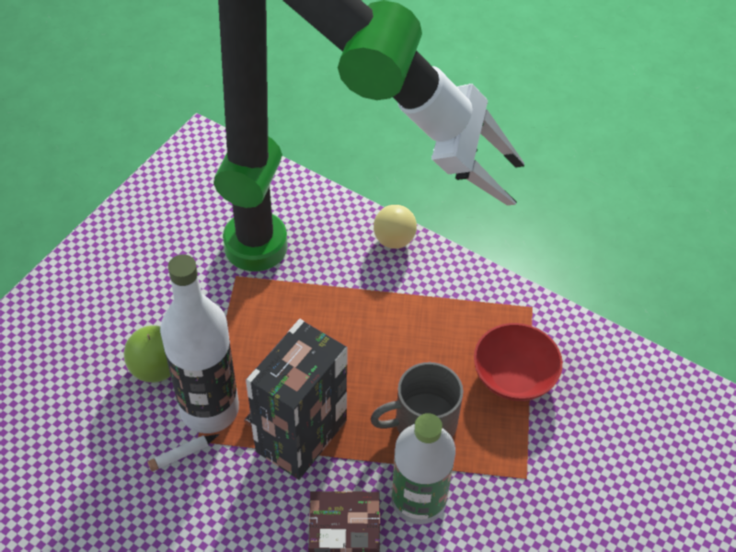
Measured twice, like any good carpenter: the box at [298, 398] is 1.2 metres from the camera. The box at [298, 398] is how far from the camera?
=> 1.2 metres
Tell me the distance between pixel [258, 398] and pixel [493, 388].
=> 0.31 metres
